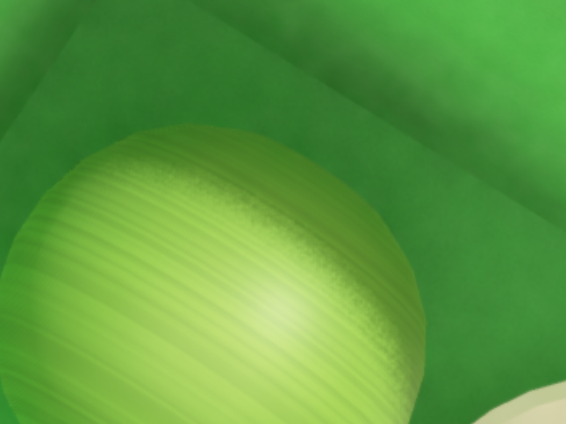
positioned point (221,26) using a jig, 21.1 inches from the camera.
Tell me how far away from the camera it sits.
Depth: 21.1 inches.
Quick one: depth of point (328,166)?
20.9 inches.
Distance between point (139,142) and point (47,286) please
Straight line: 1.2 inches.
